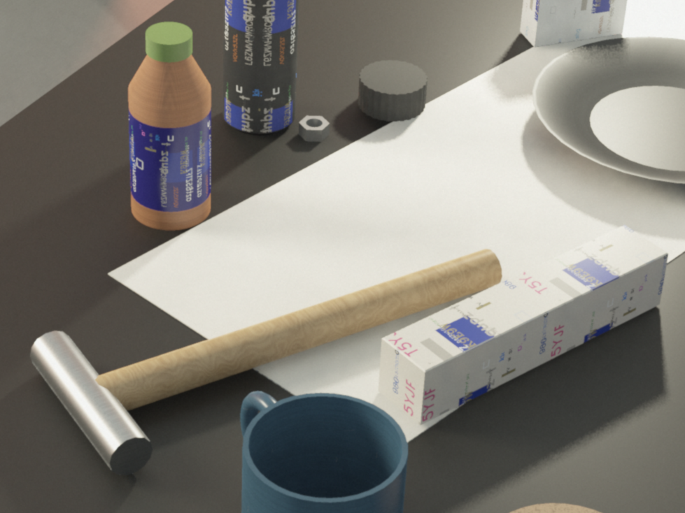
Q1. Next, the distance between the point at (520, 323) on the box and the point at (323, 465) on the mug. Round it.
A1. around 16 cm

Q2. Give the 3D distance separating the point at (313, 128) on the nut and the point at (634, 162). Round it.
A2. around 23 cm

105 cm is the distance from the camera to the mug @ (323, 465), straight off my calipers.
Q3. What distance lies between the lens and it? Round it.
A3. 105 cm

